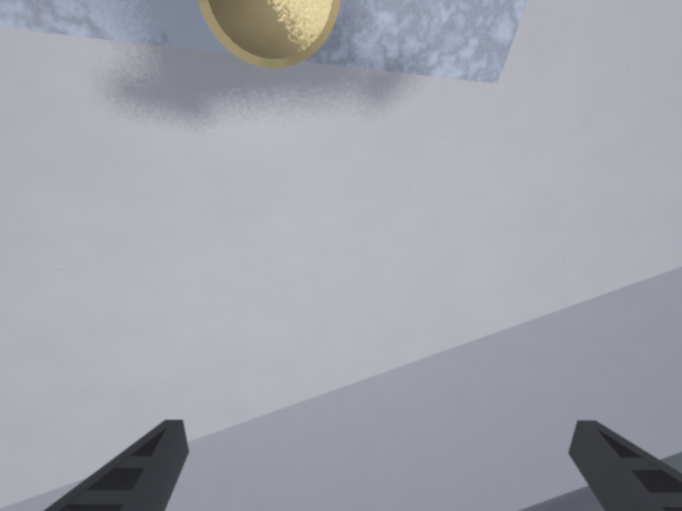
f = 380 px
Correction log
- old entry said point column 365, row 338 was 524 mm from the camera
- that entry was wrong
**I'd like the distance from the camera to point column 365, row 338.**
Roughly 471 mm

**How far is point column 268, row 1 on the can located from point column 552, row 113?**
Roughly 301 mm

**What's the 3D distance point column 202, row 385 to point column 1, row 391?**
Roughly 196 mm

